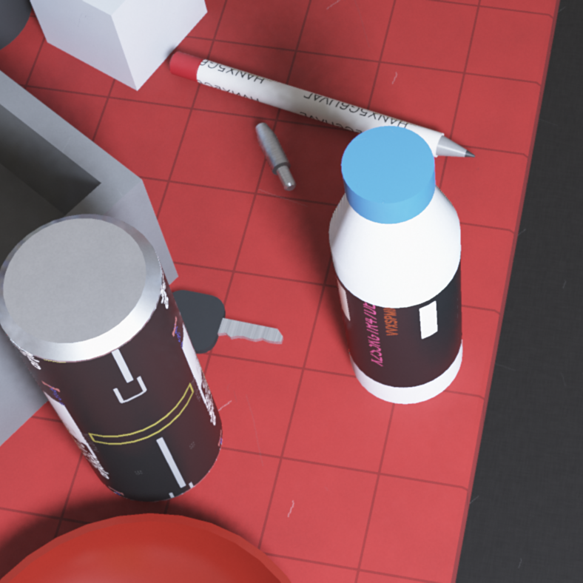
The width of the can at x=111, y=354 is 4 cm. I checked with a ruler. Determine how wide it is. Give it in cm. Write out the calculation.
Actual span = 4.0 cm (given)
There's nothing to calculate: the width is 4.0 cm.
